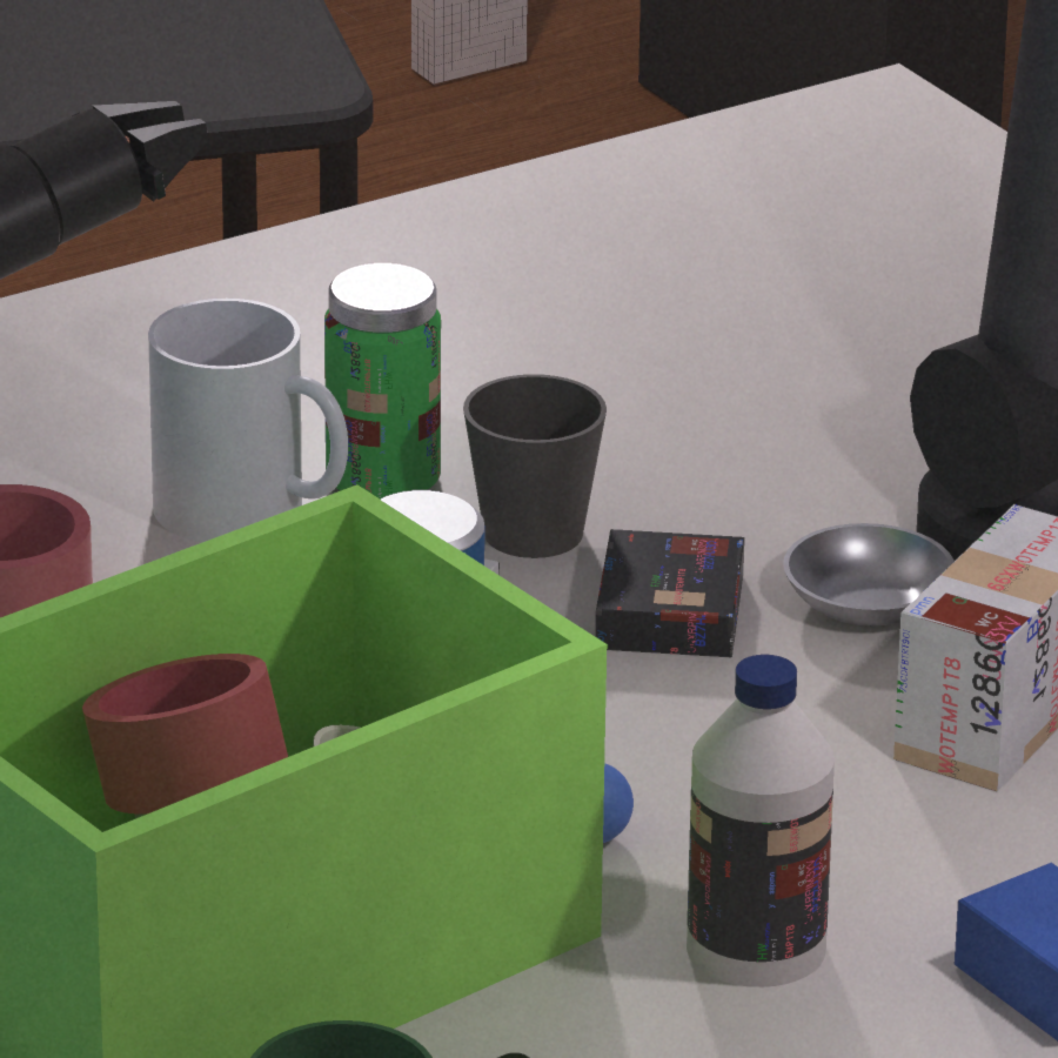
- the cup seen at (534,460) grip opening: 0.07 m
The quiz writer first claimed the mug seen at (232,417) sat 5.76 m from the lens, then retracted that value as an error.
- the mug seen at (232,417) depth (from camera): 3.06 m
